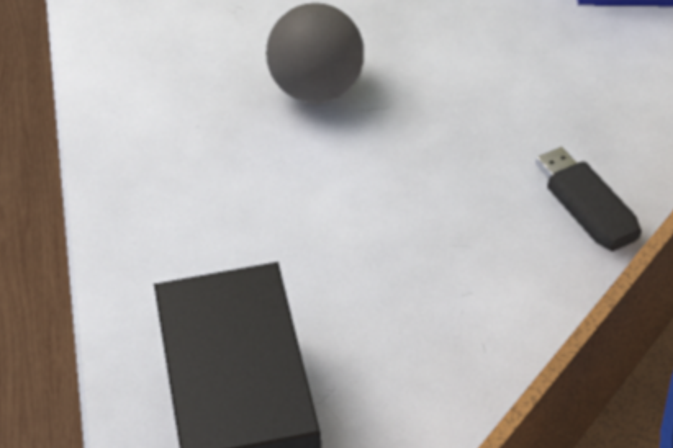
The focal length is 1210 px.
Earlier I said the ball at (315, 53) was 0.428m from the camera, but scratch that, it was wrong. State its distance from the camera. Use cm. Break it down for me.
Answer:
True size ≈ 3.9 cm
Edges: (266, 53), (364, 53)
Size in pixels = 364 − 266 = 98 px
Depth = focal length × true size / size in pixels = 1210 × 3.9 / 98 = 48.2 cm
